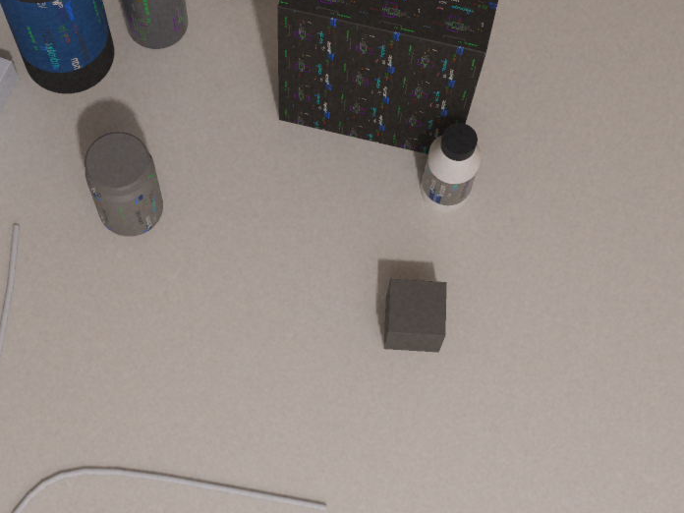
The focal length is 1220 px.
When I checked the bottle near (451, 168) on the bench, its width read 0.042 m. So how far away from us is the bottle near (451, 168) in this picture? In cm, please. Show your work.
True size = 4.2 cm (your figure)
Edges: (427, 159), (475, 175)
Apparent size = sqrt((475 - 427)^2 + (175 - 159)^2) = 51 px
Distance from the camera = focal length * true size / apparent size = 1220 * 4.2 / 51 = 100.5 cm
